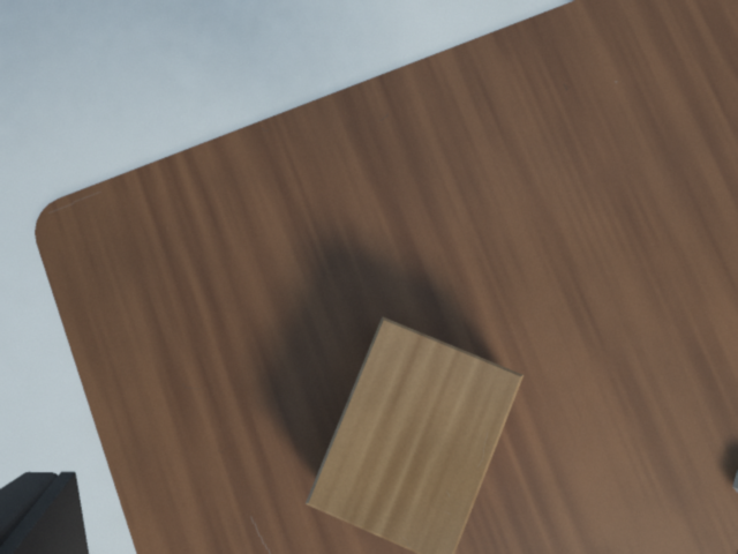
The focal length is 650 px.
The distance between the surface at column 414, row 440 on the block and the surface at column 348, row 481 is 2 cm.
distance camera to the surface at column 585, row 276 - 20 cm.
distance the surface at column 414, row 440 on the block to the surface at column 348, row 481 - 2 cm.
